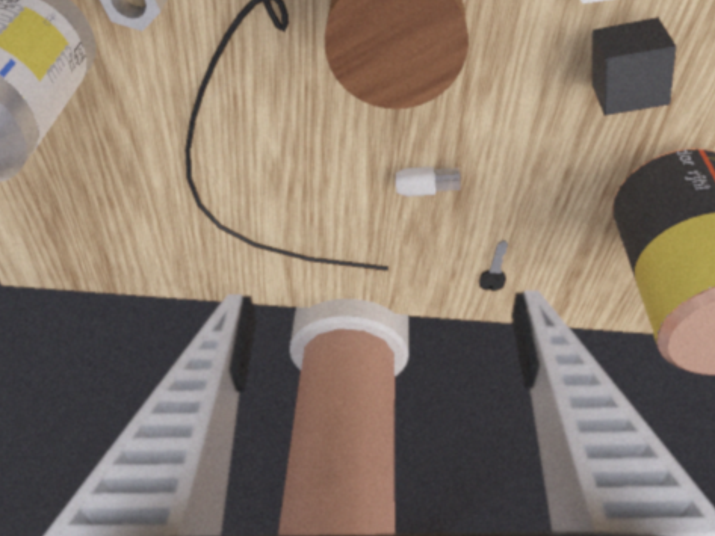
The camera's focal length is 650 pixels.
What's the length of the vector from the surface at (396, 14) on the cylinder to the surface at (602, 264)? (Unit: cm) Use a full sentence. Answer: The vector from the surface at (396, 14) on the cylinder to the surface at (602, 264) has a length of 26 centimeters.
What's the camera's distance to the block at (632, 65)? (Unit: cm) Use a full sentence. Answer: Seen from the camera, the block at (632, 65) lies at a depth of 30 centimeters.
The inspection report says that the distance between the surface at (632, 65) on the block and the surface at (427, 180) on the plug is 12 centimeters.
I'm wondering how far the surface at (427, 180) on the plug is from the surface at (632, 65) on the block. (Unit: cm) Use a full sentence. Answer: As the crow flies, the surface at (632, 65) on the block to the surface at (427, 180) on the plug is 12 centimeters.
